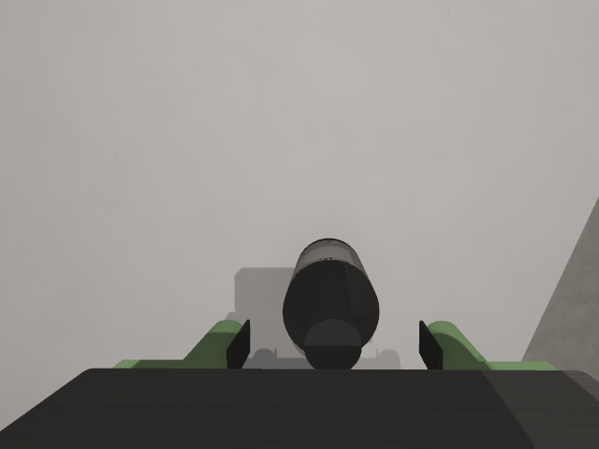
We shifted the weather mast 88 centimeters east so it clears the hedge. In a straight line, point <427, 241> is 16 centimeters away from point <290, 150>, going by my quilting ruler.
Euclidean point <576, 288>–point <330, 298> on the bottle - 137 centimeters
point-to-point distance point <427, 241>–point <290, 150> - 16 centimeters
